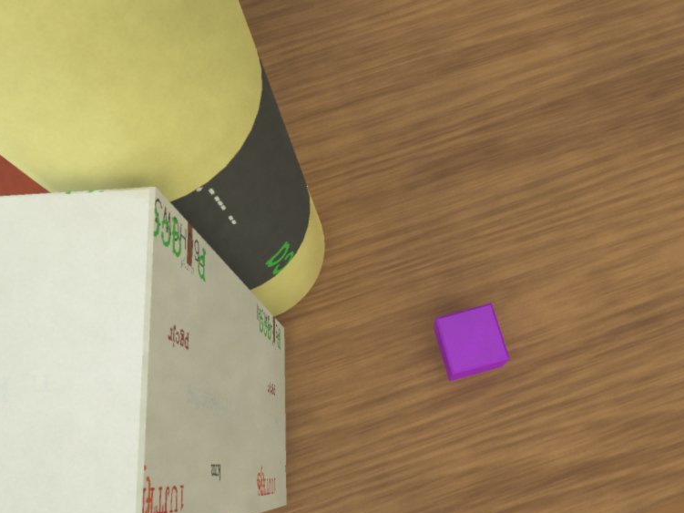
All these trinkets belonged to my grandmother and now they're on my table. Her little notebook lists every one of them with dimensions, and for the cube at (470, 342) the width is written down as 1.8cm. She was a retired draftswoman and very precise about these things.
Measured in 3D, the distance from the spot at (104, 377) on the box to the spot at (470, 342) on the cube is 11.3cm.
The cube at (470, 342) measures 1.8cm across.
